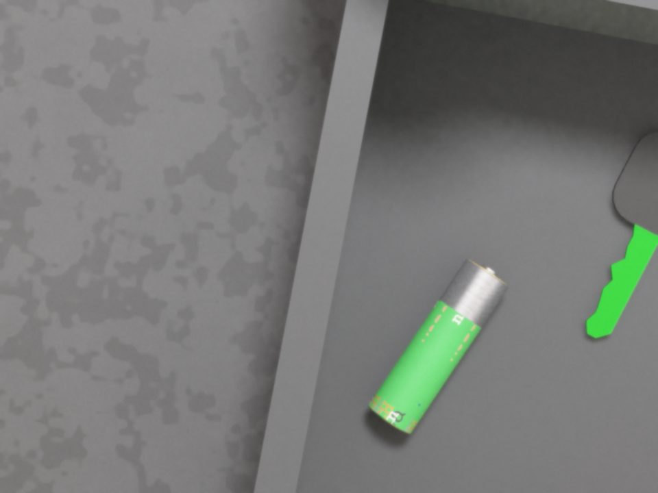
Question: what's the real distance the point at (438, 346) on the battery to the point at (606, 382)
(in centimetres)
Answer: Straight line: 5.2 centimetres.

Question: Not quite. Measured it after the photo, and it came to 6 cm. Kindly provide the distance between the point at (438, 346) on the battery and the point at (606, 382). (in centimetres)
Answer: It's 6 centimetres, as stated.

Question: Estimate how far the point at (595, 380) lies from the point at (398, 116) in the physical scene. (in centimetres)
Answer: 10.9 centimetres

